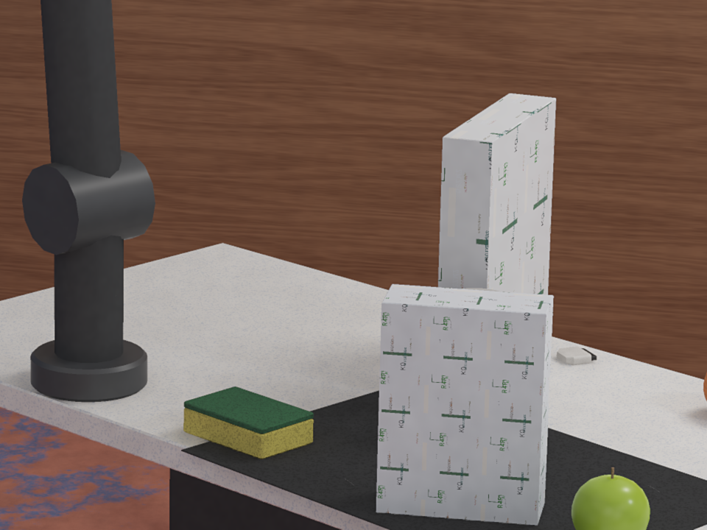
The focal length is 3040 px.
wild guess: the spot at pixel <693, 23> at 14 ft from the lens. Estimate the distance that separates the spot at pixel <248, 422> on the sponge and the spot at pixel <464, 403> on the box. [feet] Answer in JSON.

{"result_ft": 1}

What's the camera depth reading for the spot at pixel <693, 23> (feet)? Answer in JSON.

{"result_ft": 18}

